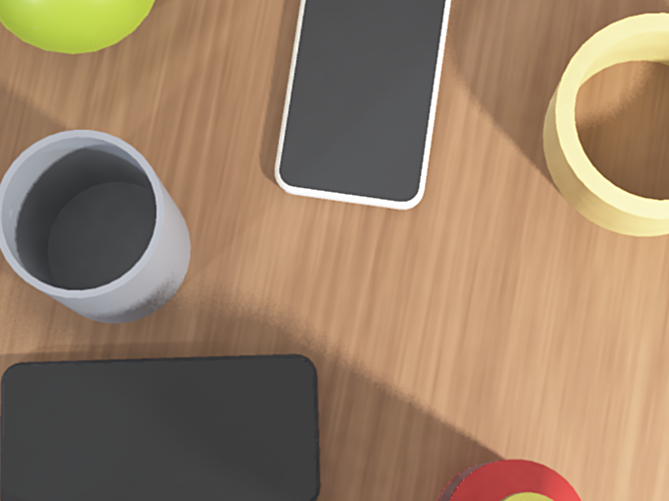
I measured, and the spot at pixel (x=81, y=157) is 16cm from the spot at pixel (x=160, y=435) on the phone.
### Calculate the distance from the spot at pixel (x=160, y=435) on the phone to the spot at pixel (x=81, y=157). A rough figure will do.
16cm

